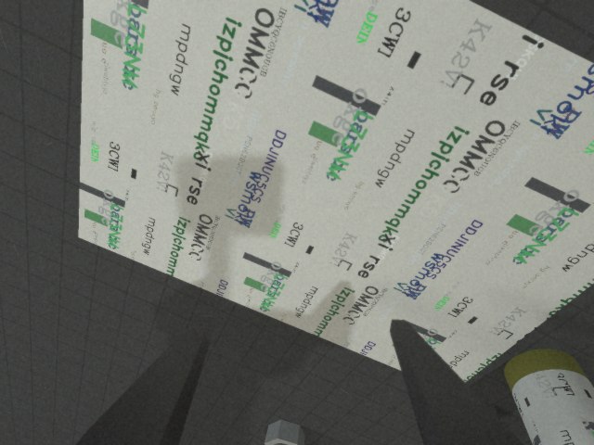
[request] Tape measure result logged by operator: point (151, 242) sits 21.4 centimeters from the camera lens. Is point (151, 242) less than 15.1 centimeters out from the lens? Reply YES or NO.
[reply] NO
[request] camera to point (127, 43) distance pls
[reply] It's 15.2 centimeters away.
